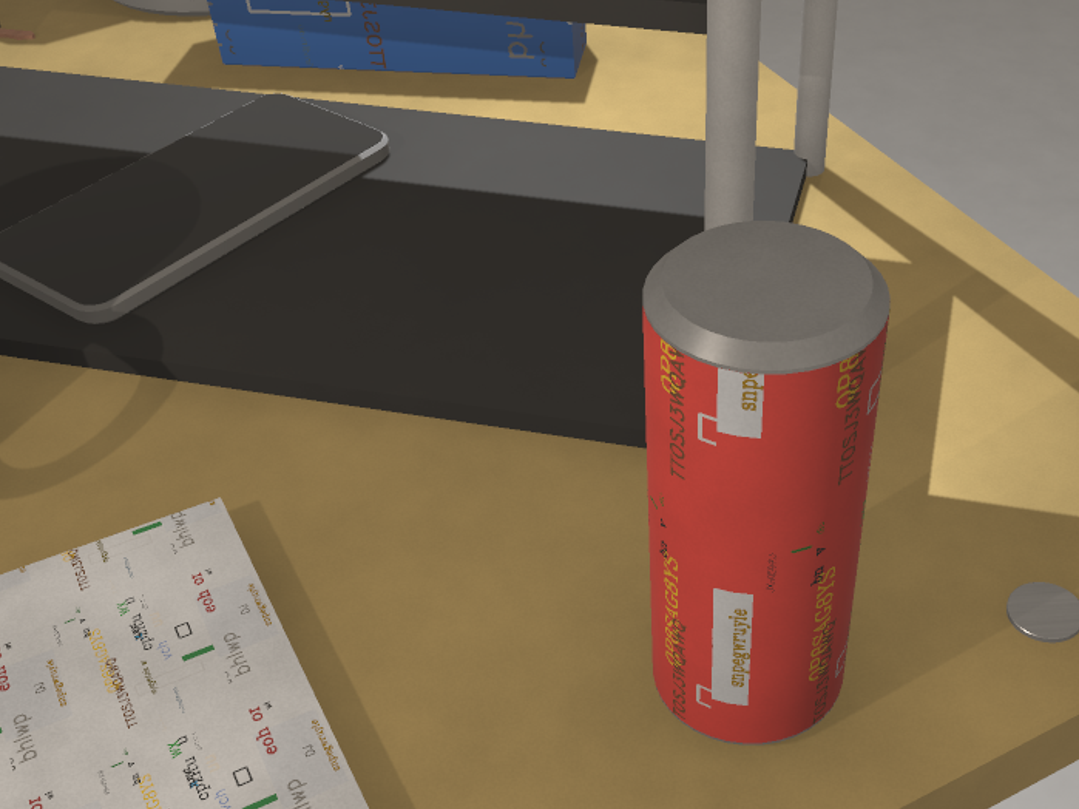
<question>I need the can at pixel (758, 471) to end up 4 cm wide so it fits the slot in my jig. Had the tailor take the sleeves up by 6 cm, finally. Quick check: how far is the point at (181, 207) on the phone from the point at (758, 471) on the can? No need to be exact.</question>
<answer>34 cm</answer>
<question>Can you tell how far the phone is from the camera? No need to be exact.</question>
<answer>53 cm</answer>
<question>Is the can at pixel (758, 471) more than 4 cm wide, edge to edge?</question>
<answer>yes</answer>
